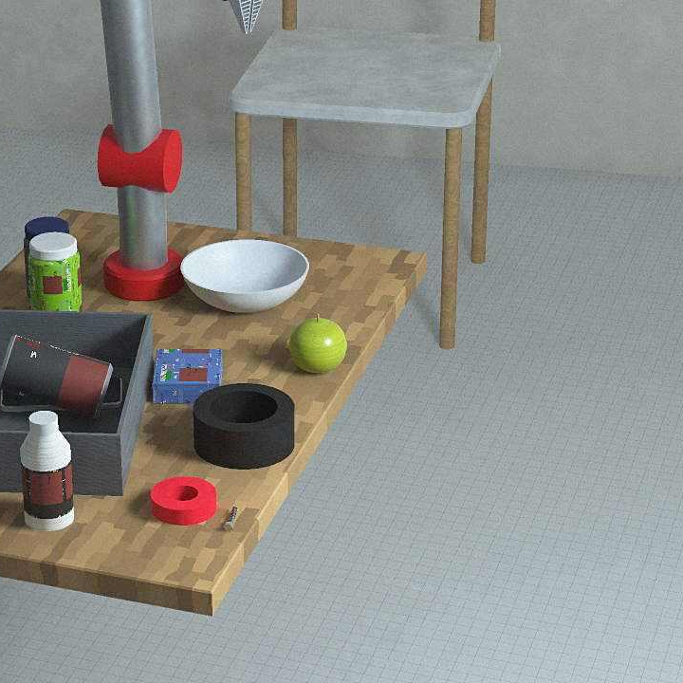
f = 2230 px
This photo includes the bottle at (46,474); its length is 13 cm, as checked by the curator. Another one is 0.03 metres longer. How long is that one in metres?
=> 0.16 metres
